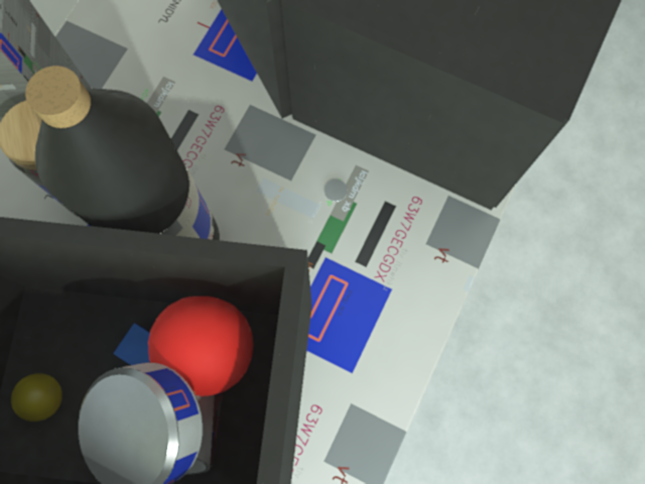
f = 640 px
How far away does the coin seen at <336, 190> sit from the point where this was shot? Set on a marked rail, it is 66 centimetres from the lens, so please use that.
66 centimetres
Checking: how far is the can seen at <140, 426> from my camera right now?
41.3 centimetres
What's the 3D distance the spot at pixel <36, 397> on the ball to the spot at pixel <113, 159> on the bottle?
28.5 centimetres
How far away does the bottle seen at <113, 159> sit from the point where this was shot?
39.1 centimetres
